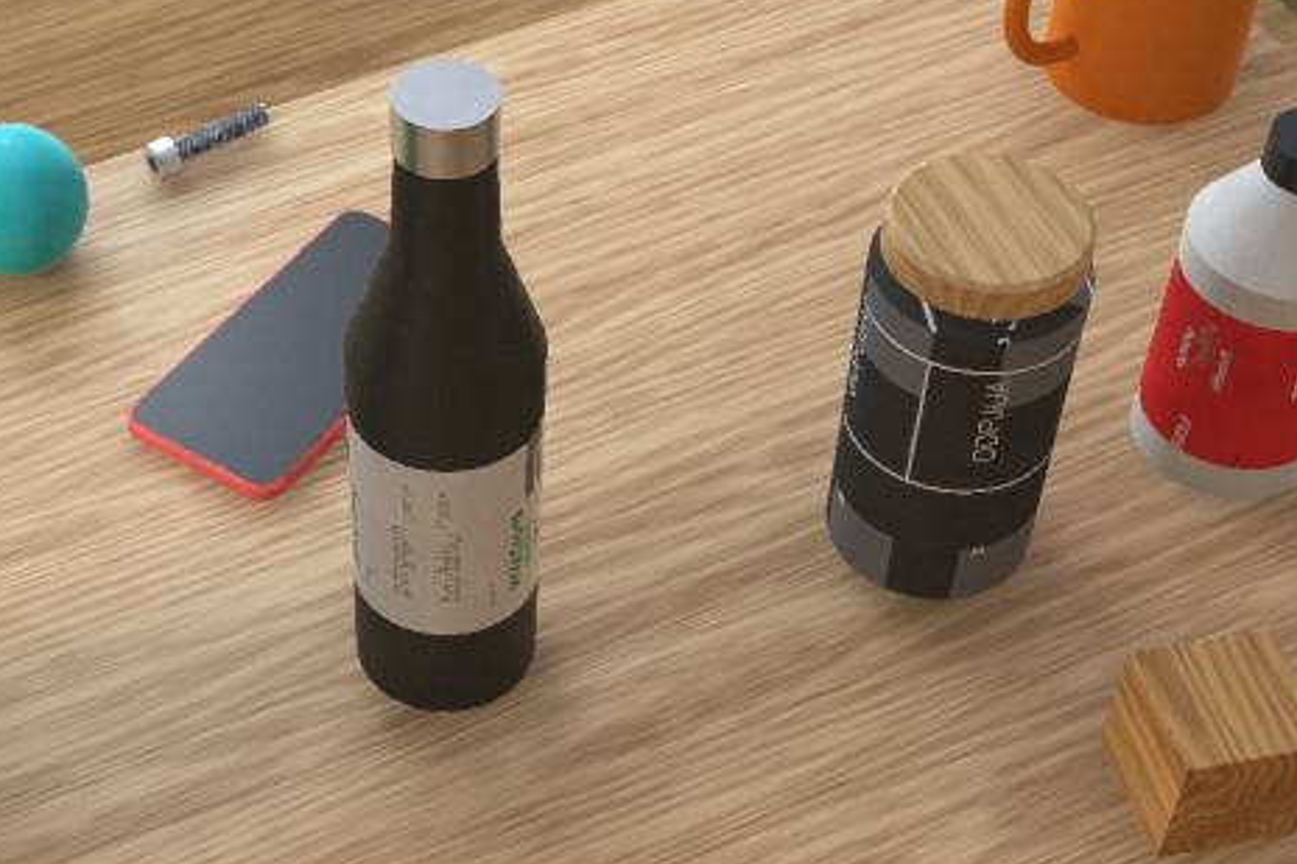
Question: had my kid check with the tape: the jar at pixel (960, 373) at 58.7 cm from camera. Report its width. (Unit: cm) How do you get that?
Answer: Distance from the camera: about 58.7 cm (as stated)
Endpoints: (853, 349), (1064, 402)
Span in the image = sqrt((1064 - 853)^2 + (402 - 349)^2) = 218 px
Focal length: about 2540 px
Physical span = distance from the camera * span in the image / focal length = 58.7 * 218 / 2540 = 5.0 cm
